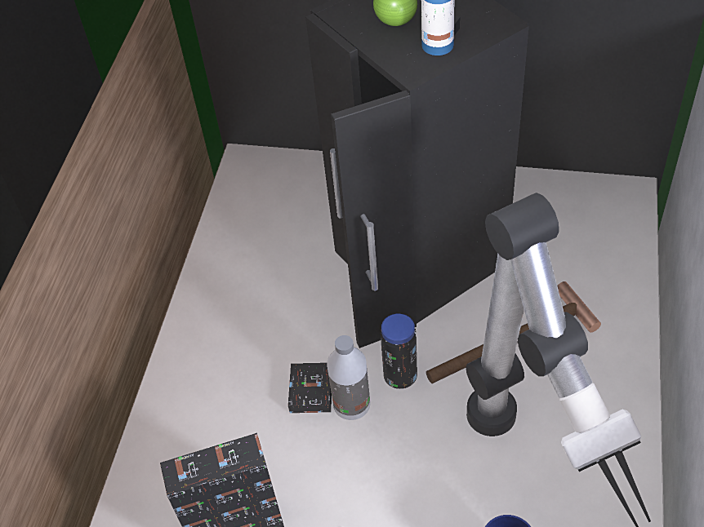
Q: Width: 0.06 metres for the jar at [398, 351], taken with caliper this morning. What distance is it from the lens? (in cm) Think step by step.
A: True size ≈ 6.0 cm (given)
Endpoints: (382, 352), (416, 351)
Size in pixels = √((416 - 382)² + (352 - 351)²) = 34 px
Focal length ≈ 980 px
Distance = focal length × true size / size in pixels = 980 × 6.0 / 34 = 172.9 cm
